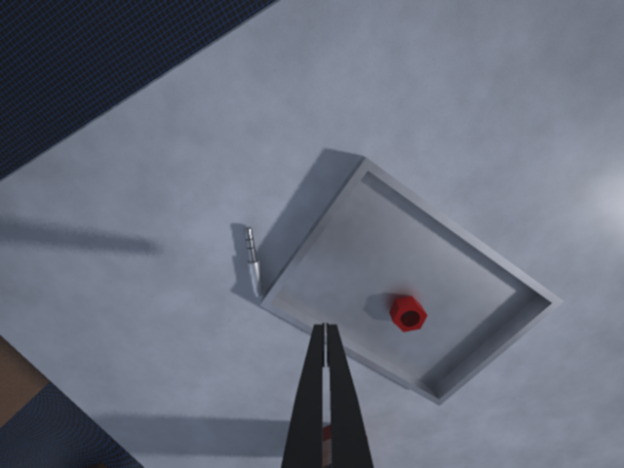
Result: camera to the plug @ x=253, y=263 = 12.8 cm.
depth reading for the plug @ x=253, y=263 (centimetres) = 12.8
